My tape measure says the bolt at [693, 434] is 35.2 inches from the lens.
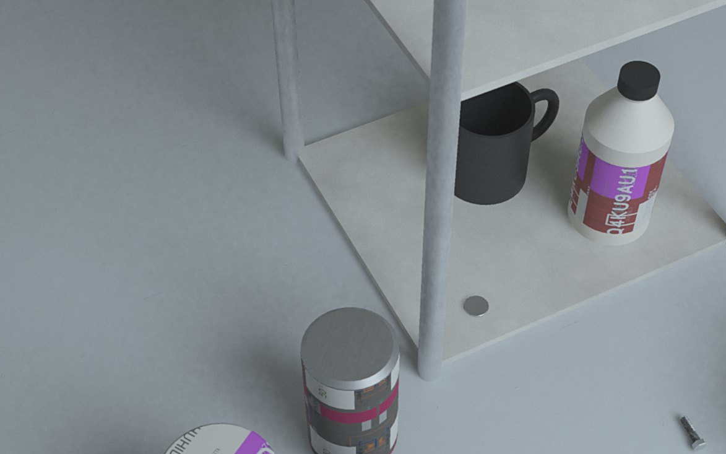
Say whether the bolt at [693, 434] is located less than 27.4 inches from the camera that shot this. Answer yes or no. No.
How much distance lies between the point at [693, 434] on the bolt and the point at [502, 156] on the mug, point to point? 10.4 inches.
